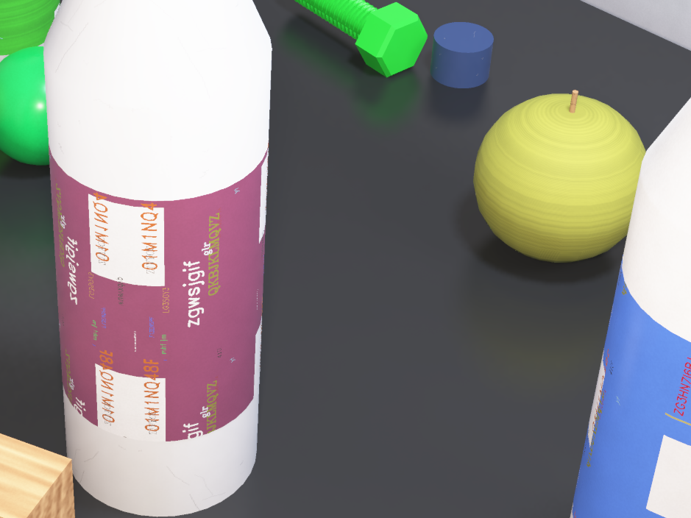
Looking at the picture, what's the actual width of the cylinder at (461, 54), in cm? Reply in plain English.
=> 3 centimetres wide.
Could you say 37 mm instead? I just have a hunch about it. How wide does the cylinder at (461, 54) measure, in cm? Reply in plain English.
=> I'd estimate 3 centimetres.
